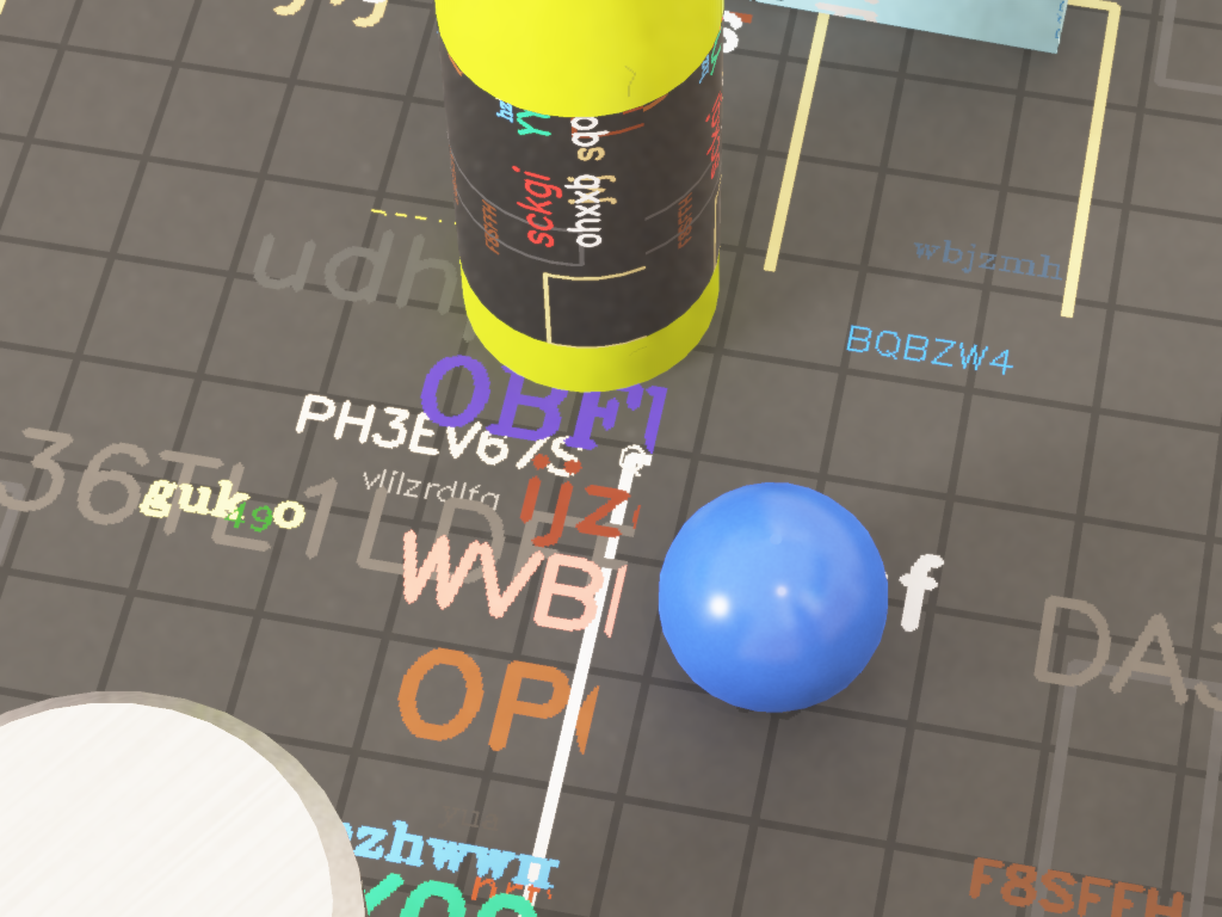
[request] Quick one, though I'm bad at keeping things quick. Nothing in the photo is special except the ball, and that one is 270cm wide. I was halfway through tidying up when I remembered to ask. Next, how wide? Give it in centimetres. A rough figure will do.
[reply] It looks closer to 4cm, so I'd double-check that 270cm.
